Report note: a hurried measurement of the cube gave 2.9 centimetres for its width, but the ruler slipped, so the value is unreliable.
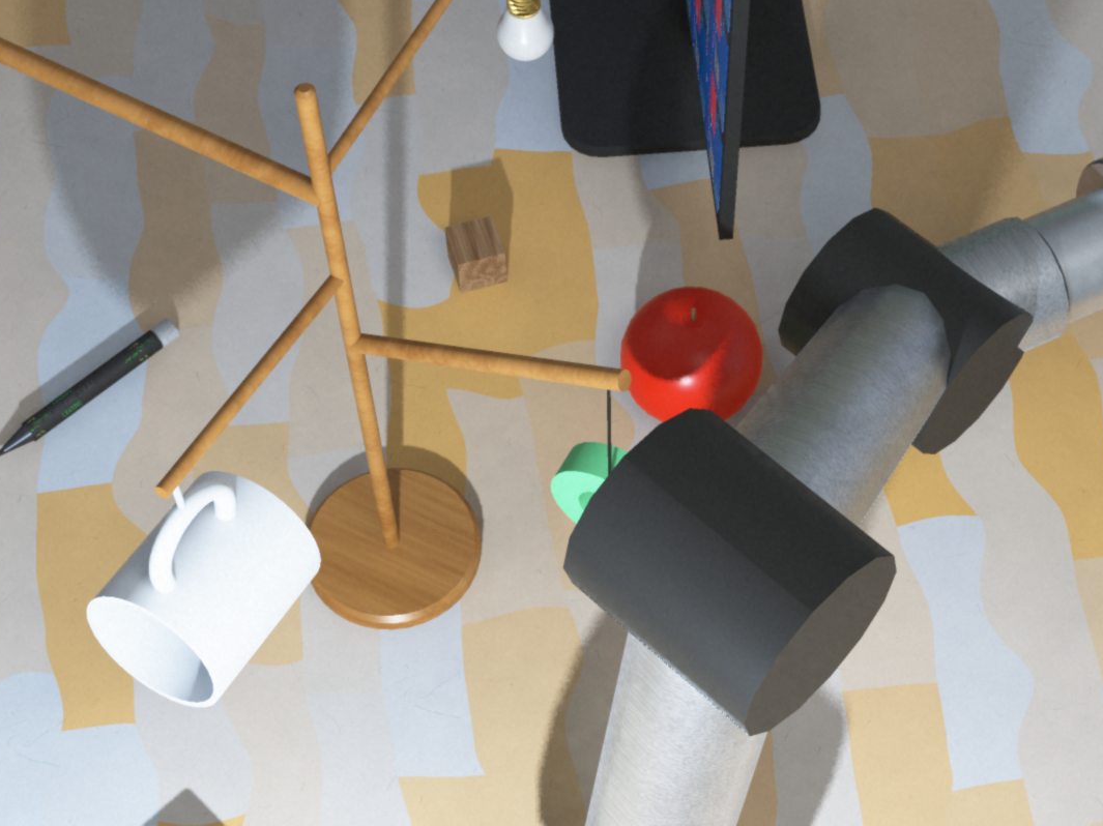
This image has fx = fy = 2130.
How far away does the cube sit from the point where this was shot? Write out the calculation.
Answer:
Actual span ≈ 3.4 cm
Edge pixels: (449, 261), (502, 247)
Span in pixels = √((502 - 449)² + (261 - 247)²) = 55 px
Depth = focal length × actual span / span in pixels = 2130 × 3.4 / 55 = 131.7 cm
